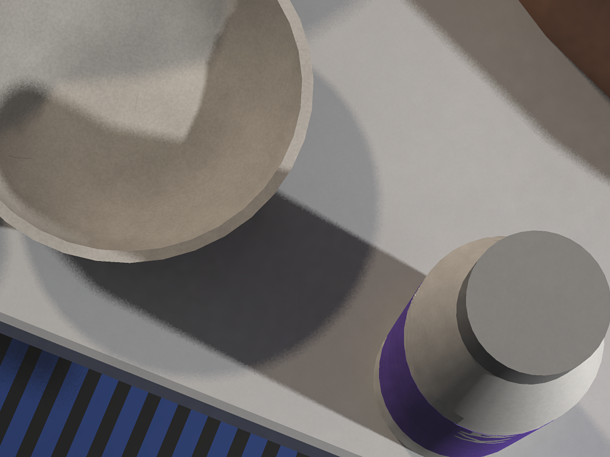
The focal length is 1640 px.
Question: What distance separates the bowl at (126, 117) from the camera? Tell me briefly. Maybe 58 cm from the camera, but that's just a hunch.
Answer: Around 45.1 cm.

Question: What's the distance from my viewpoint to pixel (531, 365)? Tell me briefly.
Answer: It's roughly 33 cm from the lens.

